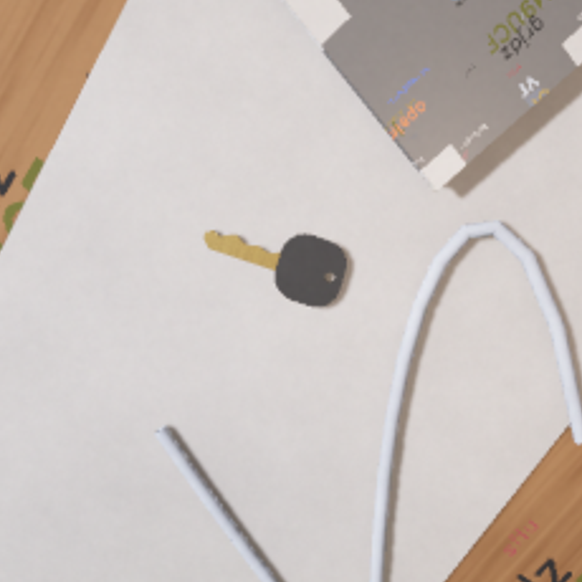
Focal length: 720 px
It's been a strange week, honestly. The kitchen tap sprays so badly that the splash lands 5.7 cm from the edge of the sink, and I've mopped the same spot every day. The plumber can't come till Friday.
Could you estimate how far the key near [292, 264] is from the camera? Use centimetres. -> about 28.6 cm
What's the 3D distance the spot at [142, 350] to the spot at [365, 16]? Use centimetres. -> about 15 cm
